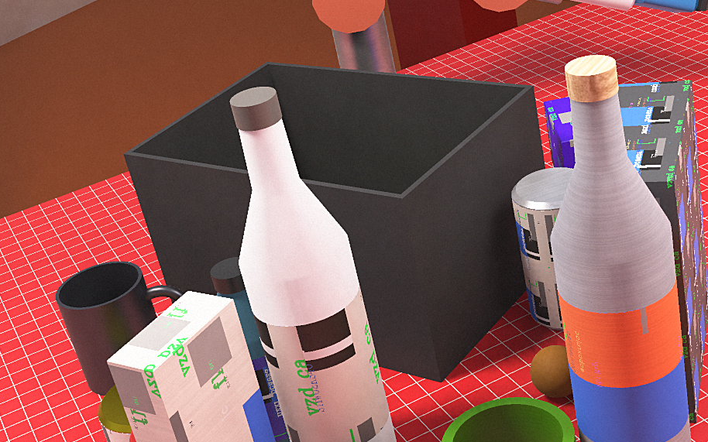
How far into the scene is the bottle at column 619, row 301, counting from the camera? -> Around 75.7 cm.
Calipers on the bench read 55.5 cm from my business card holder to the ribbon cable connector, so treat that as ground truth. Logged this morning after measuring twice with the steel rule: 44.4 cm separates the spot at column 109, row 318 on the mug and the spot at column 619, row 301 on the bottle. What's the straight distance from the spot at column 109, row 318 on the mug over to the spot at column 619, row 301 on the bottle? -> It comes to 44.4 cm.
